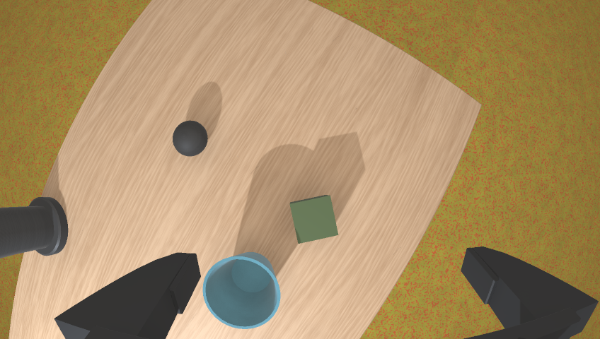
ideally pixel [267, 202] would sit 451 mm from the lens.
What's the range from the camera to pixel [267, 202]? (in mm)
356 mm.
